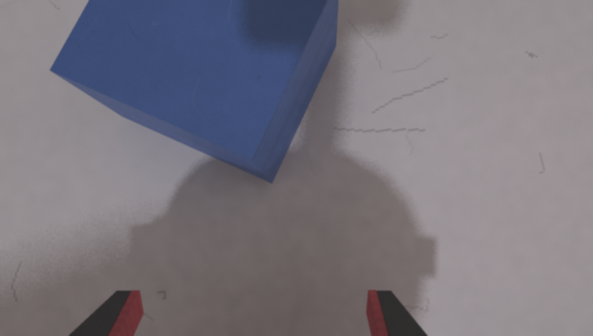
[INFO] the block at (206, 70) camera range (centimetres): 12
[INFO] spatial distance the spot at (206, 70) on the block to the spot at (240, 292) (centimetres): 8
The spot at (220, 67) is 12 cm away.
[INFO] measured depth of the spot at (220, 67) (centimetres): 12
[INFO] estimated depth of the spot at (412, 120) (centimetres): 16
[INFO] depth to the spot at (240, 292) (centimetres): 15
